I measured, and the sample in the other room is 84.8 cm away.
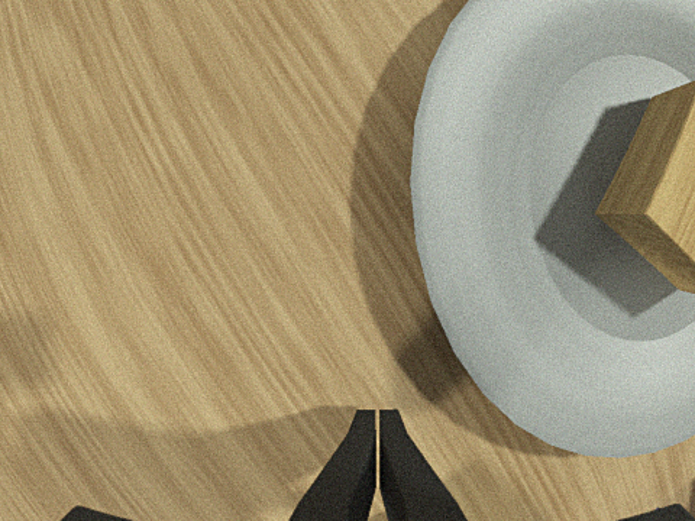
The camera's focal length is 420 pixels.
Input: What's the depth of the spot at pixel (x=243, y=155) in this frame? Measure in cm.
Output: 14.1
